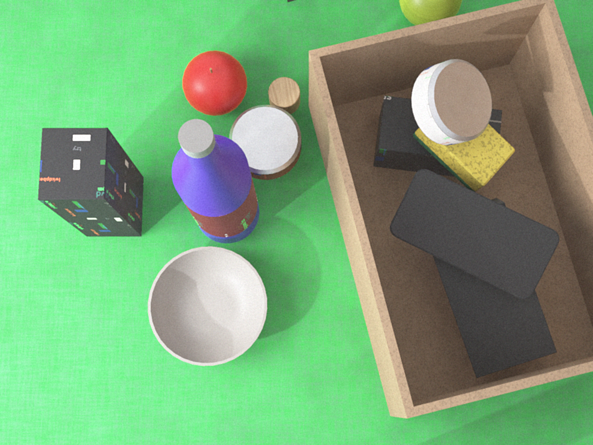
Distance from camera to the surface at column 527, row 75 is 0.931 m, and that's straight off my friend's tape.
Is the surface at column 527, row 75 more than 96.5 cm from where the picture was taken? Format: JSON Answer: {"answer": false}
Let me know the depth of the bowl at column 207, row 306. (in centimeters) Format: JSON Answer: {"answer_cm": 93}
